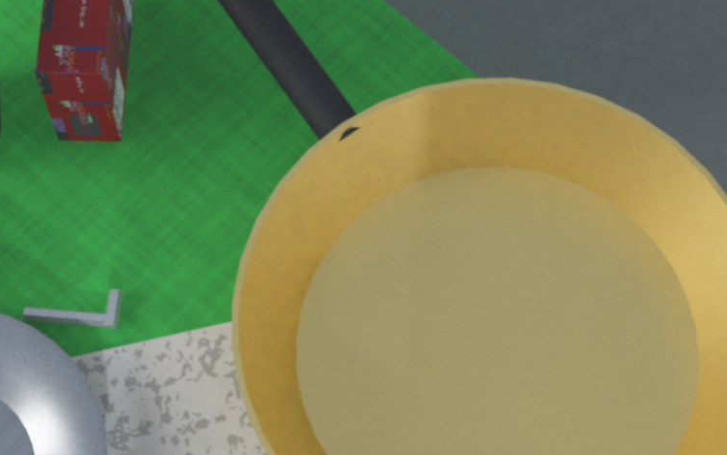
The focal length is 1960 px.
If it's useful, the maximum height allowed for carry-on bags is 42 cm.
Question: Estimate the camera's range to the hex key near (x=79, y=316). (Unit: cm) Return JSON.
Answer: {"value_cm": 91.4}

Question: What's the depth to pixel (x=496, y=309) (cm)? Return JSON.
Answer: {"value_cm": 91.4}

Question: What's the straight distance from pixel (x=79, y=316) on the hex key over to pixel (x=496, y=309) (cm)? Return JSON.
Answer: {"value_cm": 19.4}

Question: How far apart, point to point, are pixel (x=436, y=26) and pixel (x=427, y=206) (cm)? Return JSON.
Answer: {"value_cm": 74.8}

